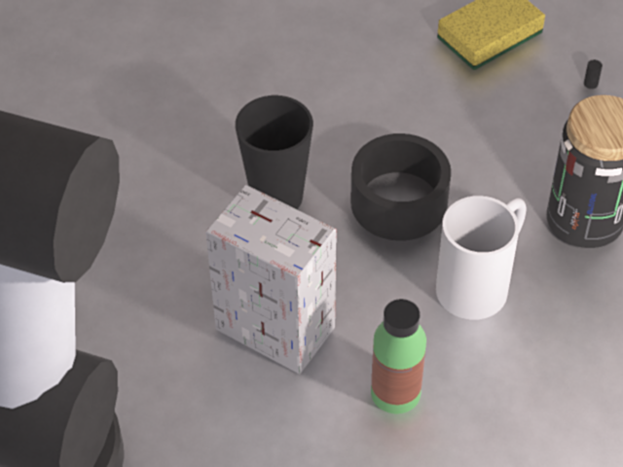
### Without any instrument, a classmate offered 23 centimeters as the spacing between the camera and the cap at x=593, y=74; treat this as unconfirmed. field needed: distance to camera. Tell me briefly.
I'd say 147.2 centimeters.

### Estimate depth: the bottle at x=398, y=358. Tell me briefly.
The bottle at x=398, y=358 sits about 118.5 centimeters away.

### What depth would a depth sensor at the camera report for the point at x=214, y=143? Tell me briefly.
Around 144.7 centimeters.

